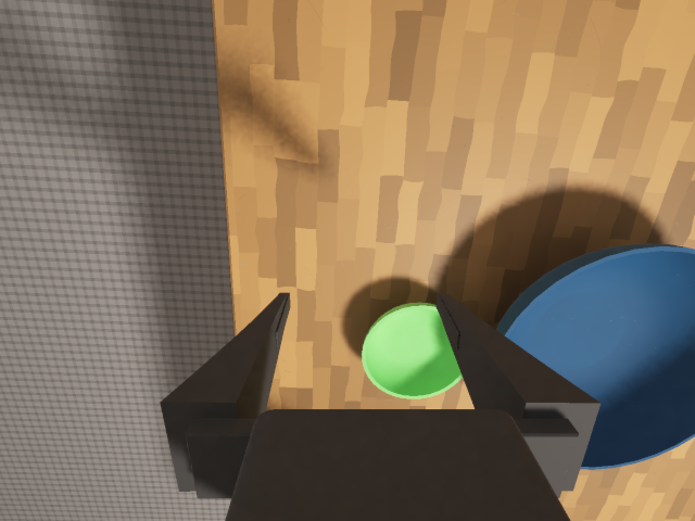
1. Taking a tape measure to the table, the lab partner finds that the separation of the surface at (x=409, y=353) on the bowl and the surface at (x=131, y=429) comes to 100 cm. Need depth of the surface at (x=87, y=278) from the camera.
80.1 cm
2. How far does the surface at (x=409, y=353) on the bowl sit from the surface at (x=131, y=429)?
100 cm
